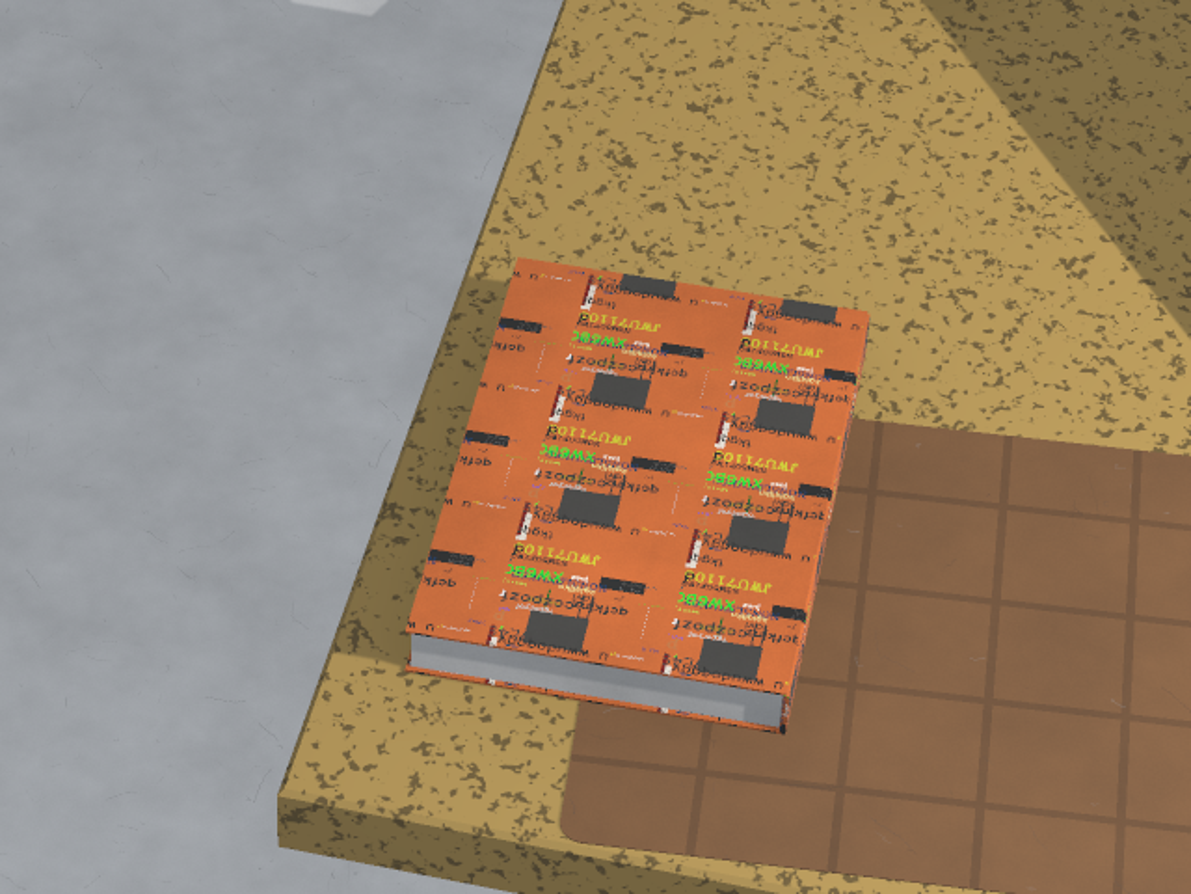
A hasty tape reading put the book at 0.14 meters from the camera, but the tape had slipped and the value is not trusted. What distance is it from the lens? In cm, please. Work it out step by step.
True size: about 12.8 cm
Endpoints: (460, 454), (826, 531)
Size in the image = sqrt((826 - 460)^2 + (531 - 454)^2) = 374 px
Focal length: about 4330 px
Distance = focal length * true size / size in the image = 4330 * 12.8 / 374 = 148.2 cm
